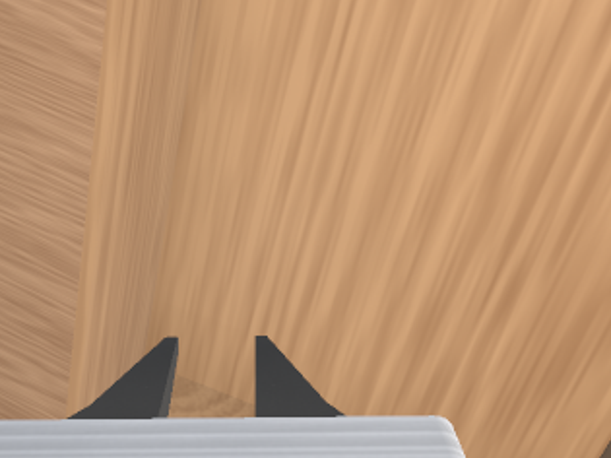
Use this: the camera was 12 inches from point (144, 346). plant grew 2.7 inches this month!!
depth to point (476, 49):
8 inches
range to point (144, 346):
12 inches
